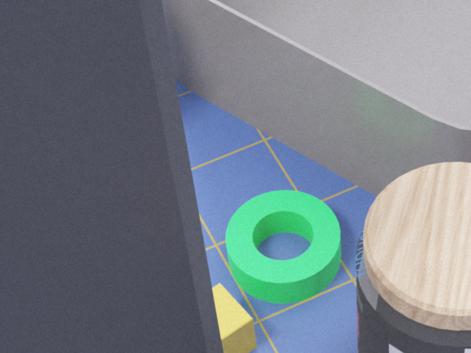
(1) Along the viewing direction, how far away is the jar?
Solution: The distance from the camera to the jar is 0.548 metres.
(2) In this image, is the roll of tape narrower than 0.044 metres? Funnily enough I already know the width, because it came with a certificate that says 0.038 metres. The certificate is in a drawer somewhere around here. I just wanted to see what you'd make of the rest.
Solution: yes
